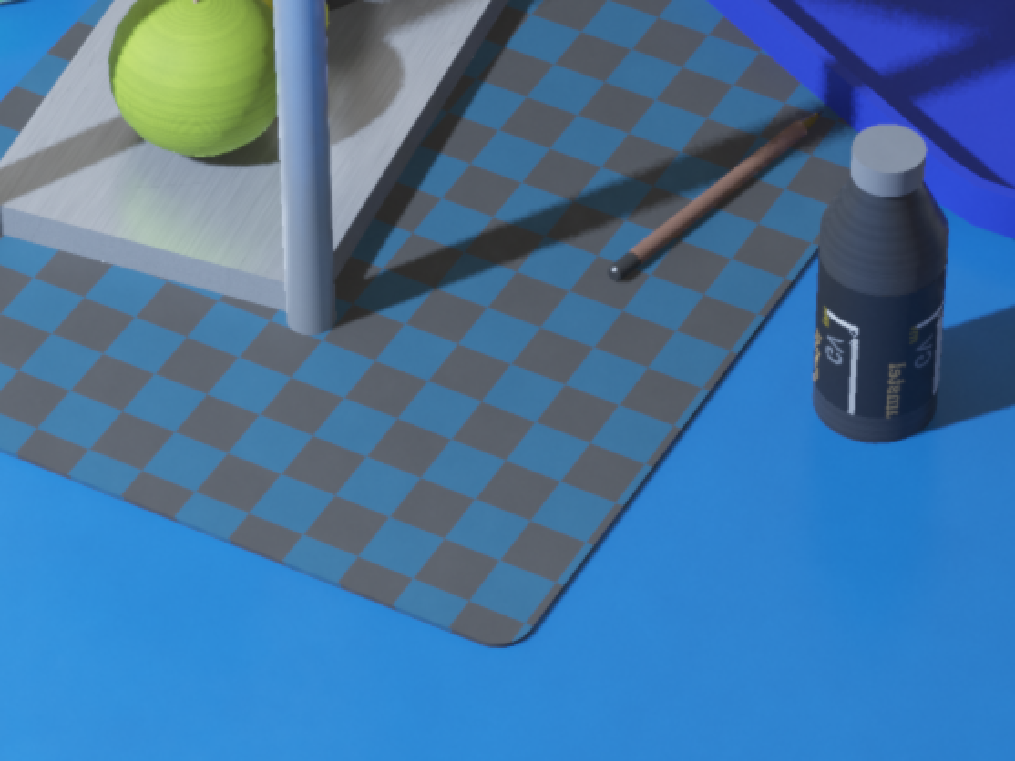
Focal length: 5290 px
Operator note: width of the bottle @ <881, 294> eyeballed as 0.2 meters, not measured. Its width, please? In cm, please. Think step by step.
Distance from the camera ≈ 217.3 cm
Edges: (819, 280), (944, 287)
Span in pixels = √((944 − 819)² + (287 − 280)²) = 125 px
Physical span = distance from the camera × span in pixels ÷ focal length = 217.3 × 125 ÷ 5290 = 5.1 cm
